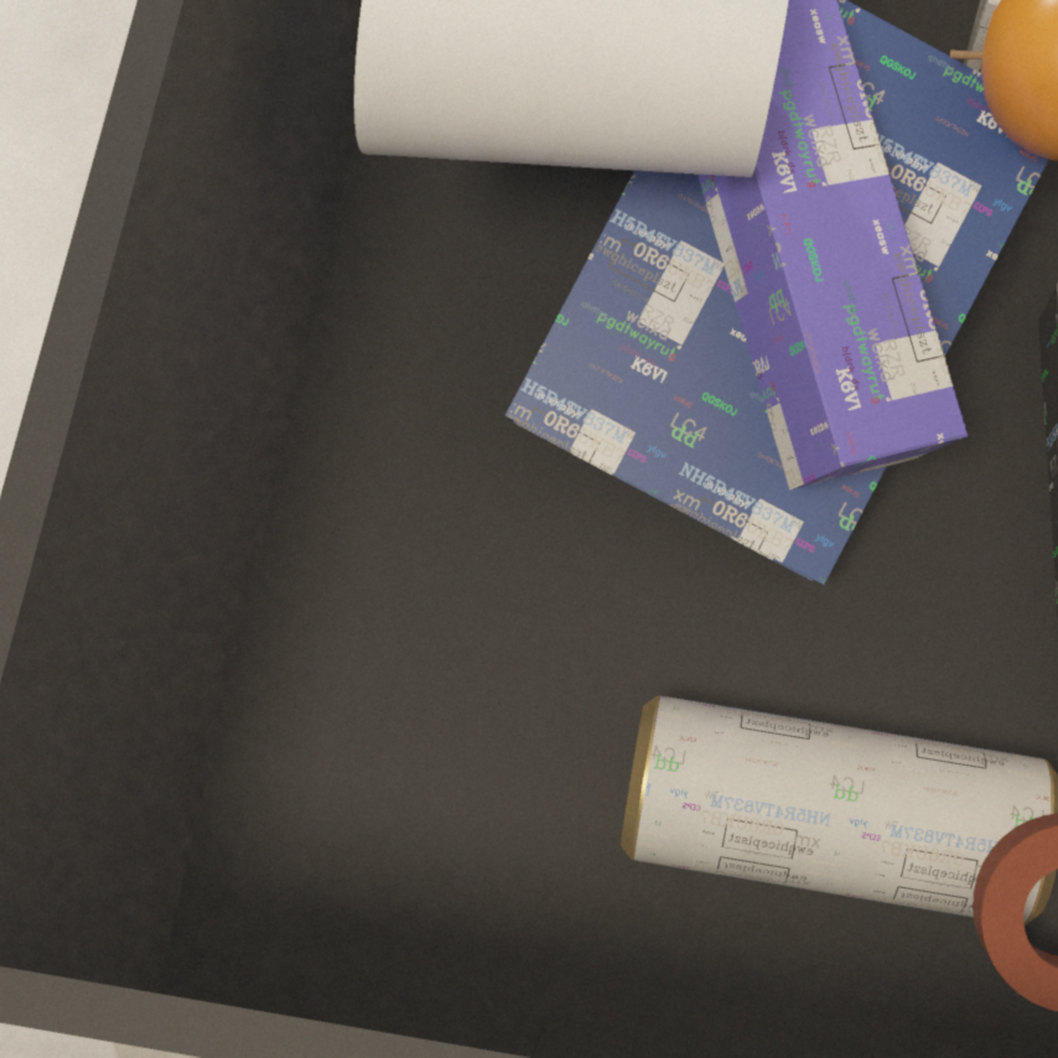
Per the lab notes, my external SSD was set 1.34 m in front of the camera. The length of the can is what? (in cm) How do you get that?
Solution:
Distance from the camera ~ 58.8 cm
Opposite edges: (632, 775), (1001, 837)
Apparent span = sqrt((1001 - 632)**2 + (837 - 775)**2) = 374 px
Focal length ~ 1920 px
Real span = distance from the camera * apparent span / focal length = 58.8 * 374 / 1920 = 11.5 cm
